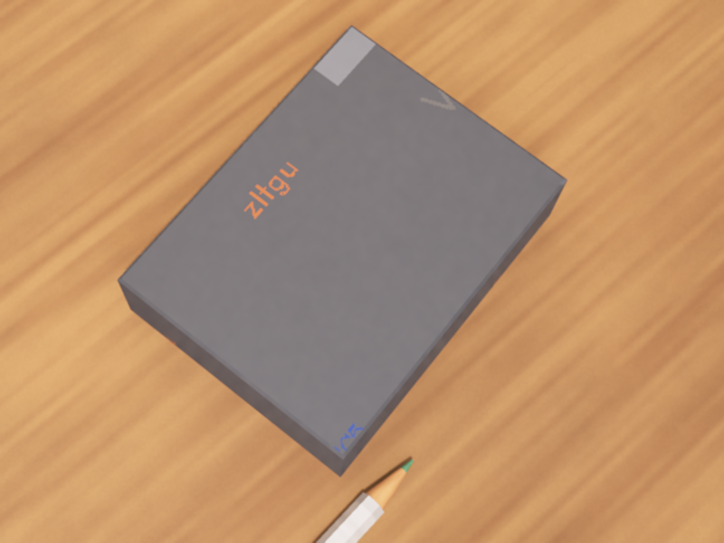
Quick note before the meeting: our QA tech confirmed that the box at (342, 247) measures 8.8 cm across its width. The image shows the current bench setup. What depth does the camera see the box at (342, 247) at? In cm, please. 28.5
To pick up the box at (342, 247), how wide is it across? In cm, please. 8.8
